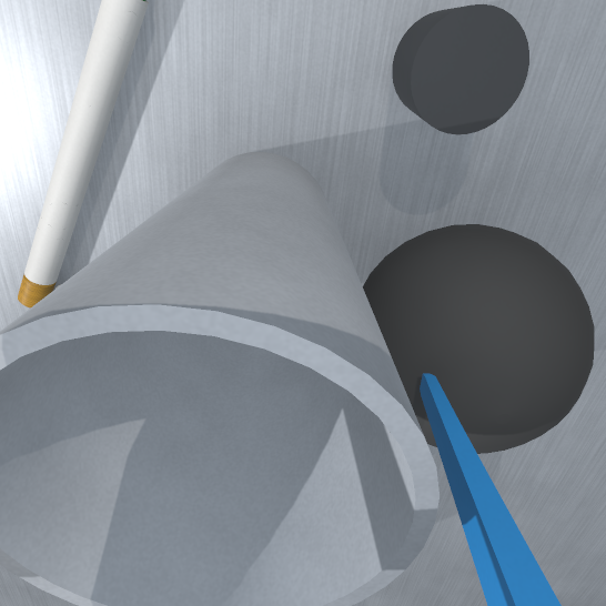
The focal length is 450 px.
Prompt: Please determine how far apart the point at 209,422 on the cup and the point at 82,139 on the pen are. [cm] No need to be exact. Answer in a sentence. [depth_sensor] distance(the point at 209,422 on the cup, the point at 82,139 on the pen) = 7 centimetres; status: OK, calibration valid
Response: It comes to 7 centimetres.

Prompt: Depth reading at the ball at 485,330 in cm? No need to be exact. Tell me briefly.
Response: Depth: 8 centimetres.

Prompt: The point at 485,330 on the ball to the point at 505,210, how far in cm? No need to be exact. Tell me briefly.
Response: Straight line: 5 centimetres.

